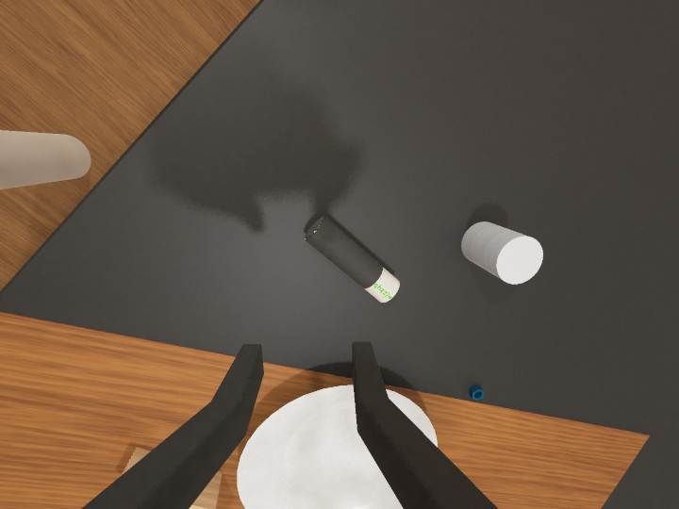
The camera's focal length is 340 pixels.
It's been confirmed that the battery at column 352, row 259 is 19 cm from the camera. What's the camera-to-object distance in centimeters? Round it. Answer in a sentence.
Relative to the camera, the battery at column 352, row 259 sits at a depth of 19 cm.
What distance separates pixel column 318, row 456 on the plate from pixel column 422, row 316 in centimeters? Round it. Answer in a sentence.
The Euclidean distance from pixel column 318, row 456 on the plate to pixel column 422, row 316 measures 13 cm.
